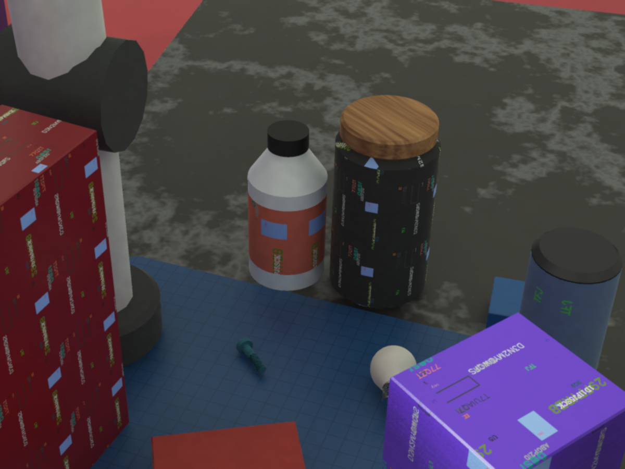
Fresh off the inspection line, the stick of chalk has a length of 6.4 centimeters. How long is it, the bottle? Looks like 13 centimeters.
